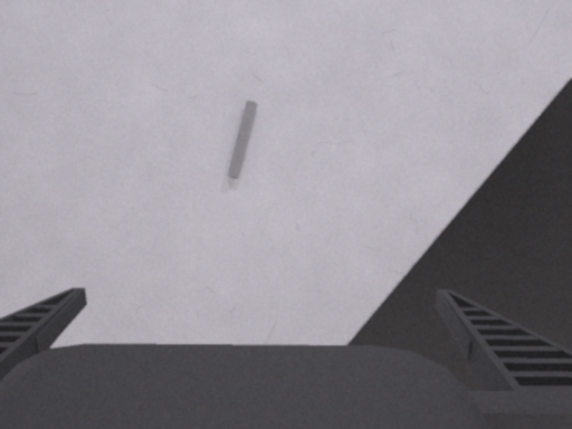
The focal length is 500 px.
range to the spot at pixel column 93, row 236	36 centimeters.
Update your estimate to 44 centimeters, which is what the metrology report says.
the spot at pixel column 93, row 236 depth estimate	44 centimeters.
